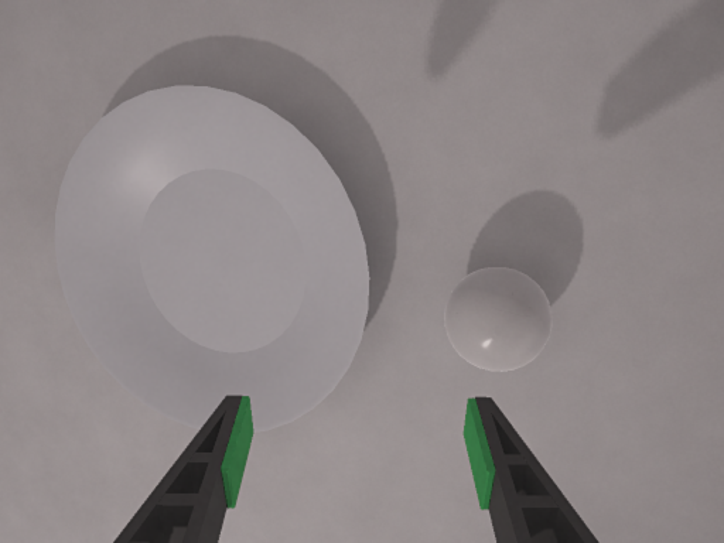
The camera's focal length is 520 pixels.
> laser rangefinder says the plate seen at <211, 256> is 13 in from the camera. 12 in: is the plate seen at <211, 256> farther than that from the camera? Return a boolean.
True
